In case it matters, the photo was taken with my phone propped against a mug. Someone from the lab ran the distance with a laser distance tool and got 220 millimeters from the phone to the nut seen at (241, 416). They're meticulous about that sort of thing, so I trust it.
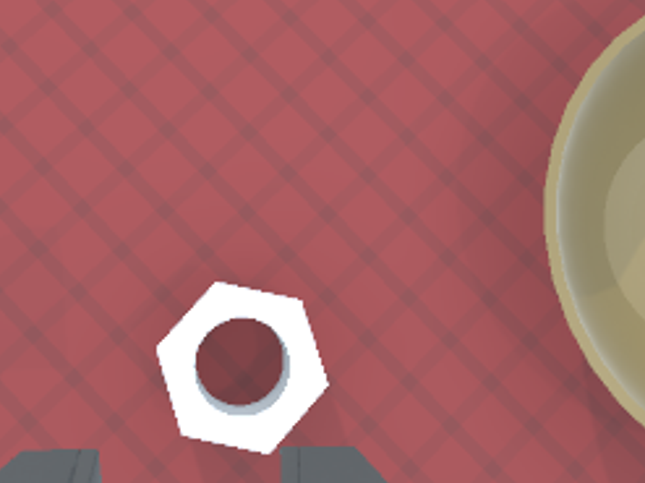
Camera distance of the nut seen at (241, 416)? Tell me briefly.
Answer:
Based on your figure, 220 millimeters.
